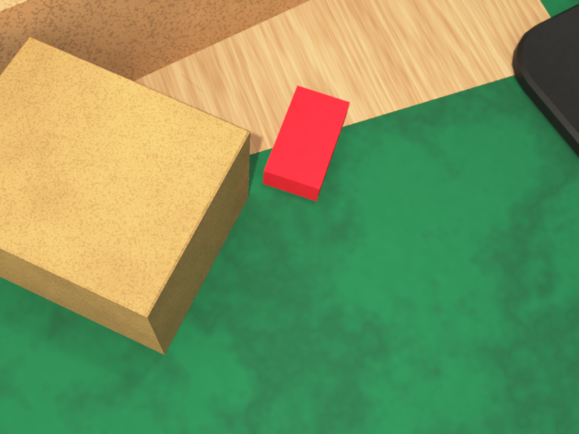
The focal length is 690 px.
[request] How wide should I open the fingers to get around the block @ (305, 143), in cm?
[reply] around 2.6 centimeters
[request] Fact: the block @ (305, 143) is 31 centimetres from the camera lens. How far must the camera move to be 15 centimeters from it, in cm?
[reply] 16 centimeters
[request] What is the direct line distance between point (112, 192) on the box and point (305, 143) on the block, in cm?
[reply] around 10 centimeters
